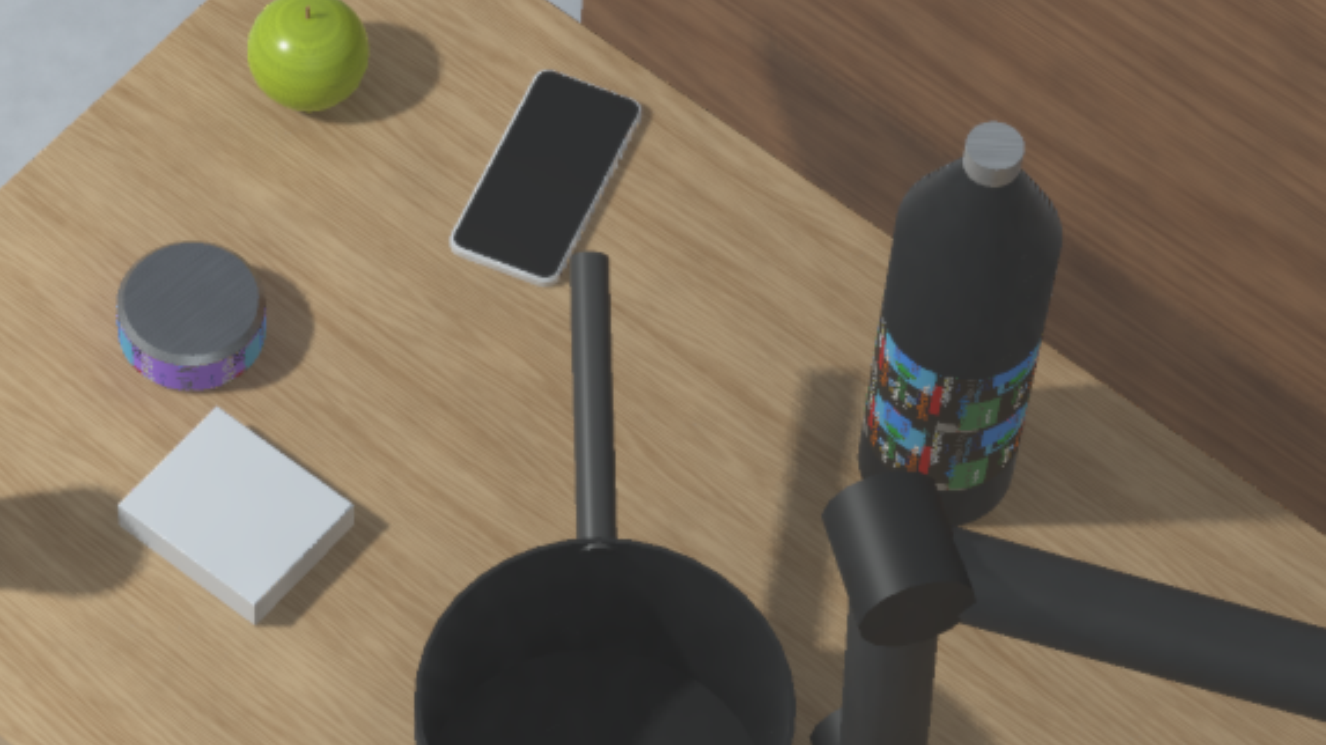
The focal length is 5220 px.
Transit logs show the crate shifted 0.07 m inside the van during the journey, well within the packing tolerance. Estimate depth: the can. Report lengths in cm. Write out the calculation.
Actual size ≈ 8.4 cm
Opposite edges: (116, 315), (264, 315)
Size in the image = 264 - 116 = 148 px
Depth = focal length · actual size / size in the image = 5220 · 8.4 / 148 = 296.3 cm
